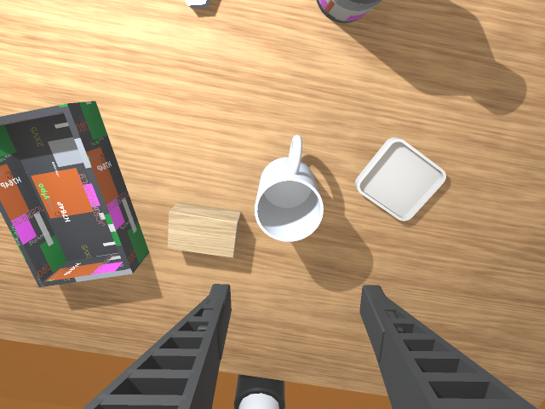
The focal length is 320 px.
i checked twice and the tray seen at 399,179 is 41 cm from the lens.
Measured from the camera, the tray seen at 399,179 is 41 cm away.
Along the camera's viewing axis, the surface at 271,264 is 46 cm out.
